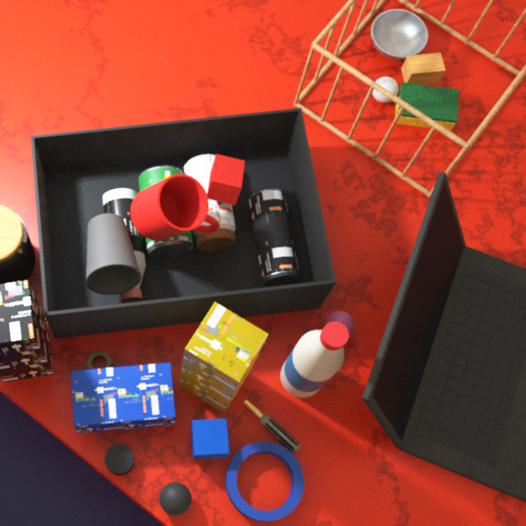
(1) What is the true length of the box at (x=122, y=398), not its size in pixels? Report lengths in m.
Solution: 0.131 m end to end.
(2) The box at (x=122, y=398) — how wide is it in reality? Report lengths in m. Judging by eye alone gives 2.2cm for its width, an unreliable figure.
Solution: Roughly 0.081 m.
